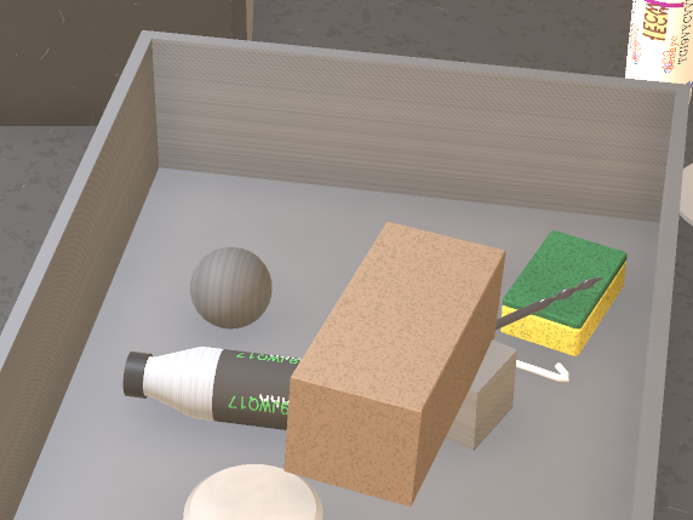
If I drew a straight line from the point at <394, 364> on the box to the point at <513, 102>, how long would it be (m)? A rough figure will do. 0.3
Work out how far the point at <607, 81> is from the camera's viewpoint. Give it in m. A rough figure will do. 1.5
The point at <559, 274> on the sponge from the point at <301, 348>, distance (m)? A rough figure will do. 0.2
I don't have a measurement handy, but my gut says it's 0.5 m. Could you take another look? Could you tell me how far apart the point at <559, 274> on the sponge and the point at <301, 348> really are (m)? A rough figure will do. 0.2
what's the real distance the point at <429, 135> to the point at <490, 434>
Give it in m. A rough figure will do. 0.3
